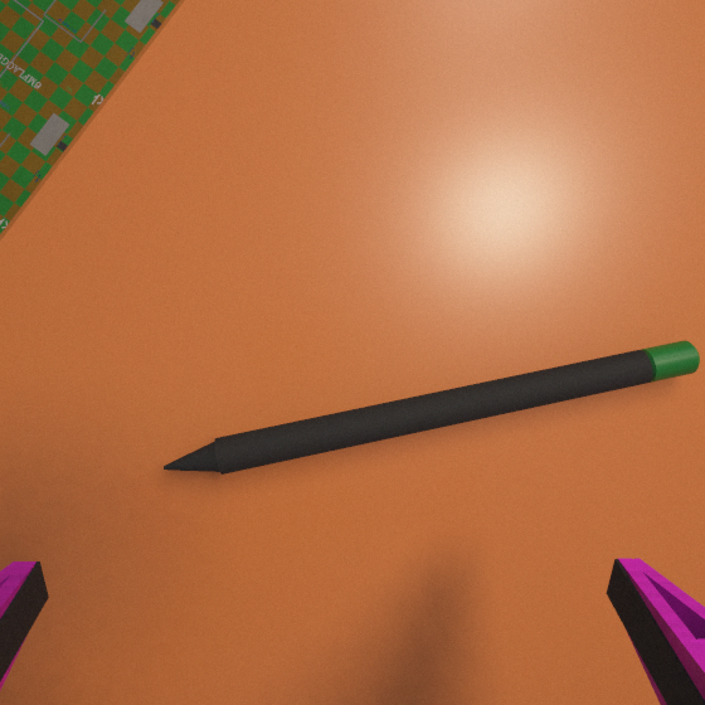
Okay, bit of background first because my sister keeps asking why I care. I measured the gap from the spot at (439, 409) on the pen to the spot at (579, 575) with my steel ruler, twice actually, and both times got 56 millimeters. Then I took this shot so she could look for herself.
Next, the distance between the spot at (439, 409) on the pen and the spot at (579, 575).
56 millimeters
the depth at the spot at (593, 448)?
144 millimeters
